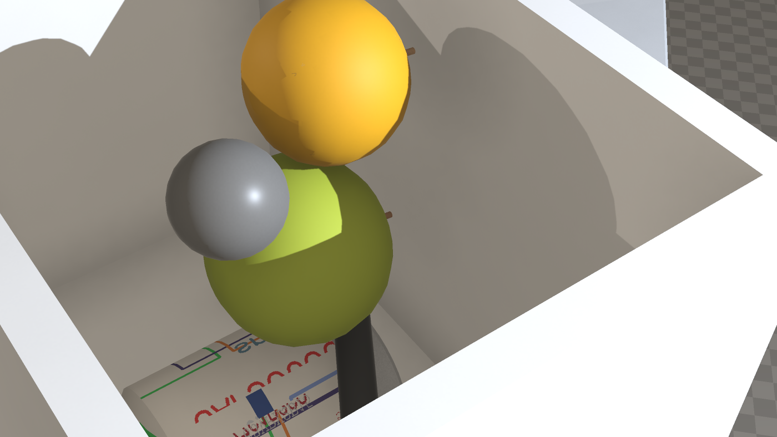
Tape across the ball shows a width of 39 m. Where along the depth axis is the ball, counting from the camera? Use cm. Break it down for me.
39 m can't be right, so I'll go by the picture.
True size: about 3.9 cm
Opposite edges: (183, 156), (270, 242)
Size in pixels = sqrt((270 - 183)^2 + (242 - 156)^2) = 122 px
Focal length: about 1080 px
Distance from the camera = focal length * true size / size in pixels = 1080 * 3.9 / 122 = 34.5 cm
